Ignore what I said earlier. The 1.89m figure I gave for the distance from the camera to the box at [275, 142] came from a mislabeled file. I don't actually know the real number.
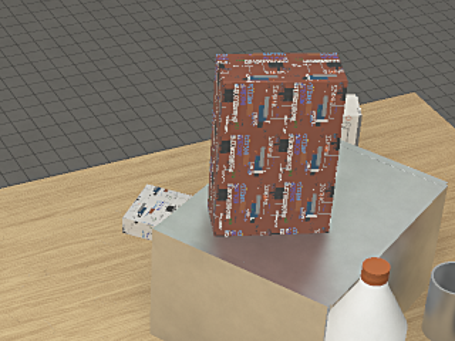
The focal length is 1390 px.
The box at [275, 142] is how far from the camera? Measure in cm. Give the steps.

Real size ≈ 15.3 cm
Endpoints: (211, 141), (338, 148)
Size in pixels = √((338 - 211)² + (148 - 141)²) = 127 px
Depth = focal length · real size / size in pixels = 1390 · 15.3 / 127 = 167.5 cm
